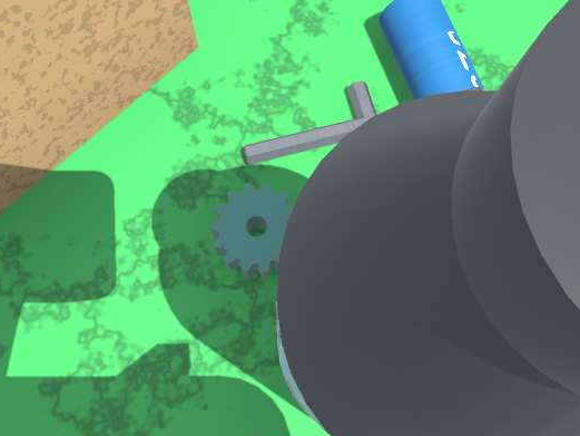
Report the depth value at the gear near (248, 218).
18.3 centimetres
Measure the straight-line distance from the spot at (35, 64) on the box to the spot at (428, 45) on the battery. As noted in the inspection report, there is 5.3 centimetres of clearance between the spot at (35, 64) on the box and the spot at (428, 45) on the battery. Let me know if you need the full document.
5.3 centimetres
